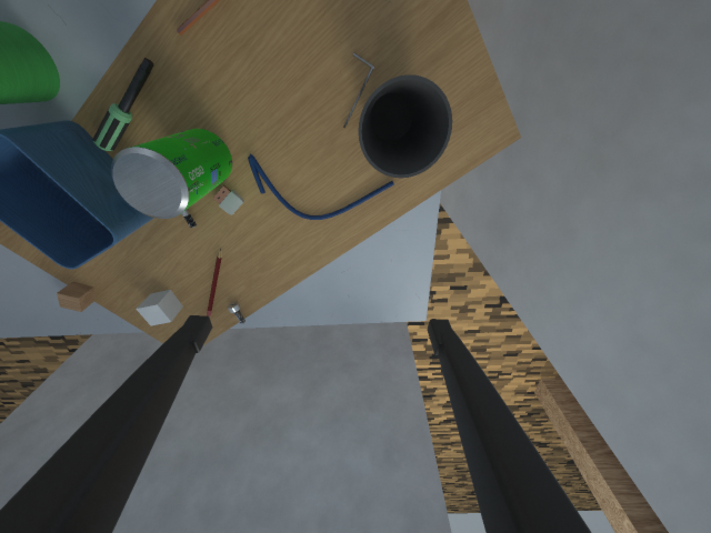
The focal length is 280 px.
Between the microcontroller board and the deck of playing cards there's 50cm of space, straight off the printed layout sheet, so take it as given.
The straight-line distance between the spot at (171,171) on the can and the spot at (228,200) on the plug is 13cm.
